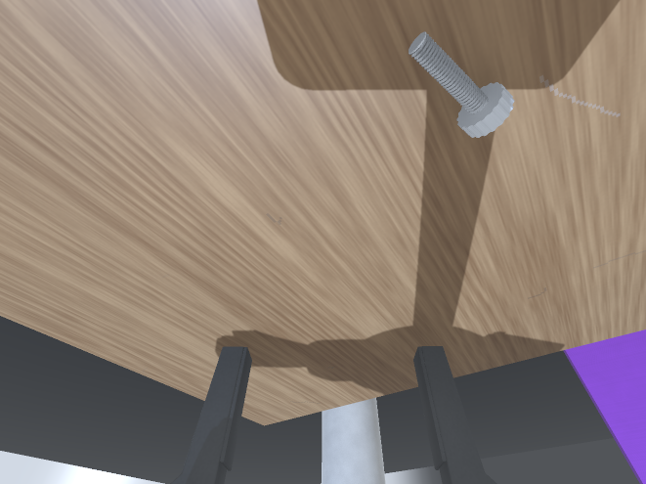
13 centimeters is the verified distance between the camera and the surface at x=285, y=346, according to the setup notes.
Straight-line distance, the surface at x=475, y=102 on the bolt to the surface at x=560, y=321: 10 centimeters.
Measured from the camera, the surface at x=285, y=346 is 13 centimeters away.
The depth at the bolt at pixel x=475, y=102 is 6 centimeters.
